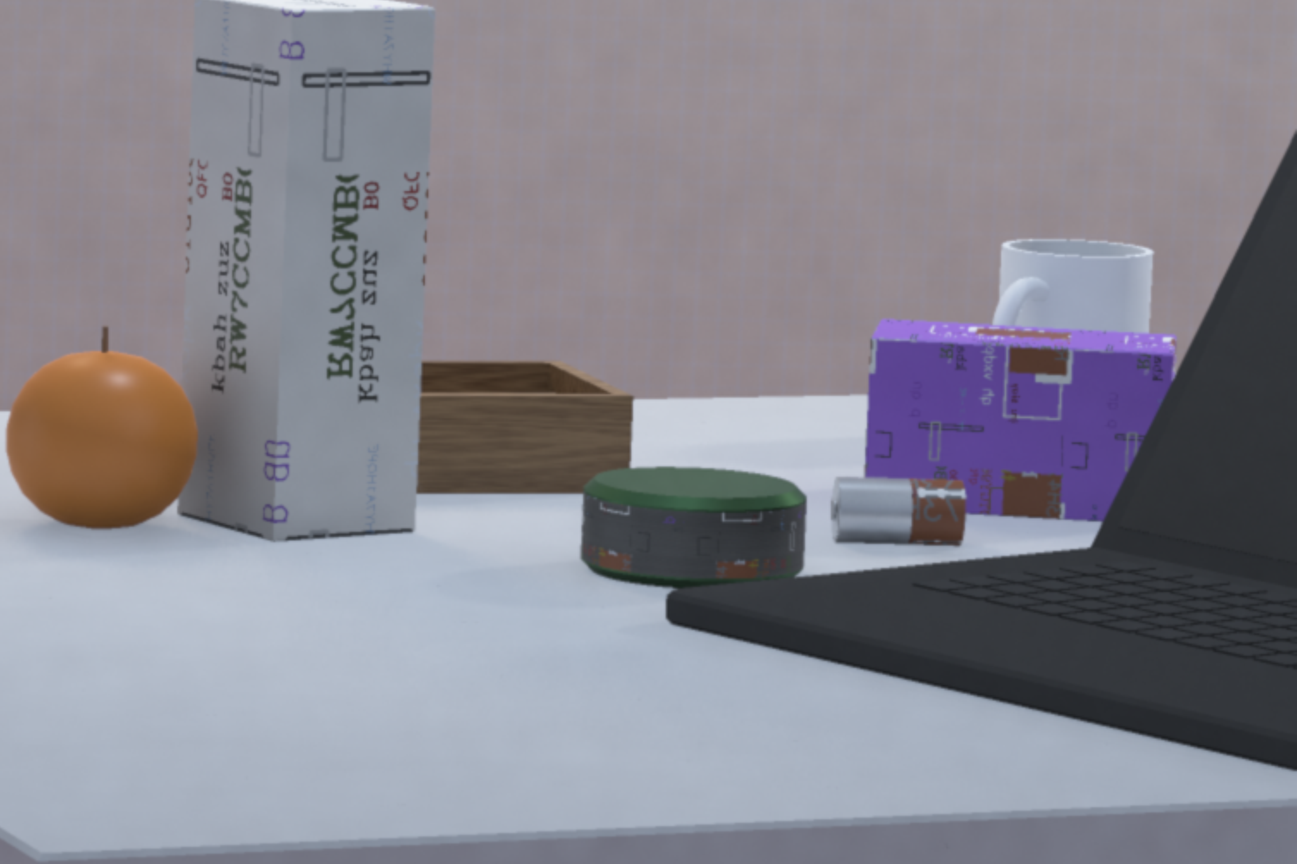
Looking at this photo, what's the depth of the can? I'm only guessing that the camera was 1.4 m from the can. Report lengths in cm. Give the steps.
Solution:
True size: about 8.4 cm
Opposite edges: (582, 527), (804, 527)
Apparent size = 804 - 582 = 222 px
Focal length: about 6740 px
Depth = focal length * true size / apparent size = 6740 * 8.4 / 222 = 255.0 cm
